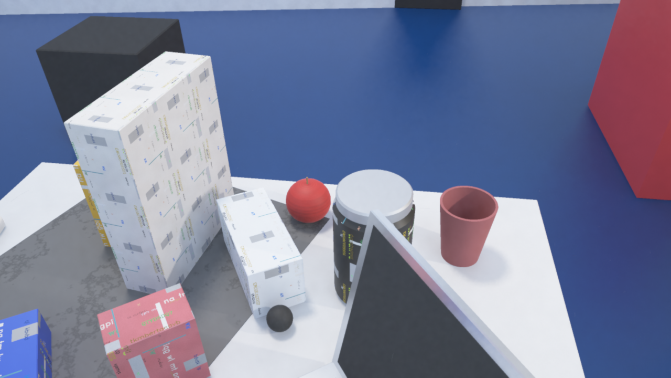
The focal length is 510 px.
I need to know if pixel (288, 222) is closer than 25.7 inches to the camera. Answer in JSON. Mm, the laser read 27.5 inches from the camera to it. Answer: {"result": false}
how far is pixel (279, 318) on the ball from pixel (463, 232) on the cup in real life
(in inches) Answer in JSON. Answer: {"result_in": 9}
